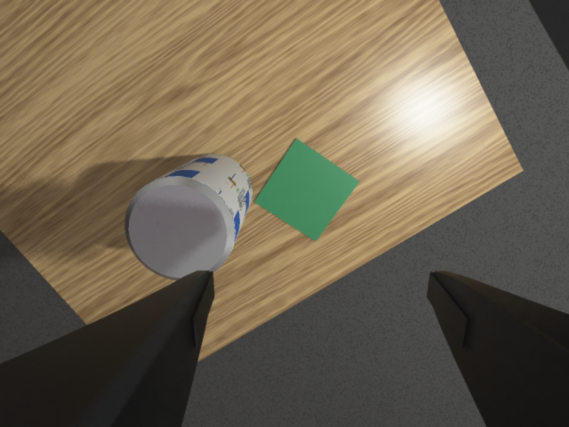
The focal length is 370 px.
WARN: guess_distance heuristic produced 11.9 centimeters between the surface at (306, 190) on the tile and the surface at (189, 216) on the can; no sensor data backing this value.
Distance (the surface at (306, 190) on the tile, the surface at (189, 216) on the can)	14 centimeters
